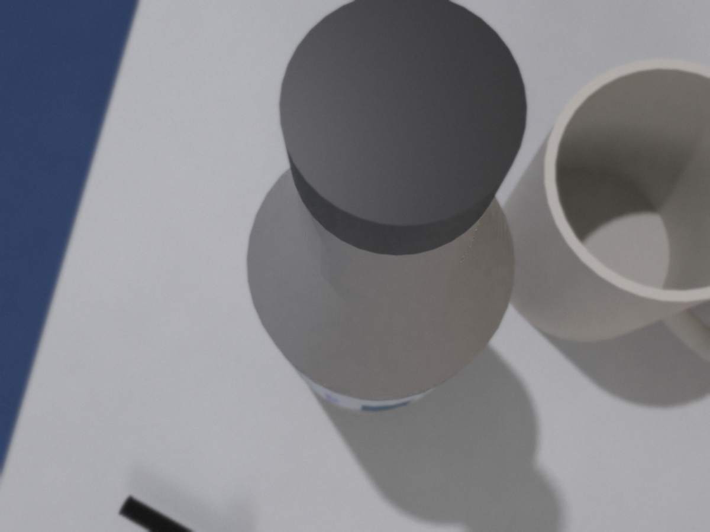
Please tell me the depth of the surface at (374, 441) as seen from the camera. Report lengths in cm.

About 33 cm

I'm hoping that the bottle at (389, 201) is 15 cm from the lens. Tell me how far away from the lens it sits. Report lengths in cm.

About 11 cm

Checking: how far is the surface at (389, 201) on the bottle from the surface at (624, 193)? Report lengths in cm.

About 26 cm

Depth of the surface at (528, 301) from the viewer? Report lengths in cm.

About 31 cm

